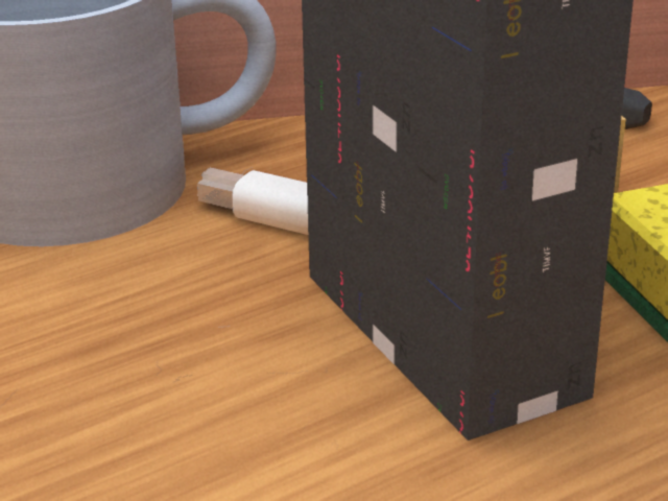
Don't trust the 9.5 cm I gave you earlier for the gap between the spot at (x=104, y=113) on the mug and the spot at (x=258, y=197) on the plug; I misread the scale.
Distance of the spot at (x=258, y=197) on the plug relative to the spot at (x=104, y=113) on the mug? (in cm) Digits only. 5.6
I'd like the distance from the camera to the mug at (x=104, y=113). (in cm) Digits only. 41.1
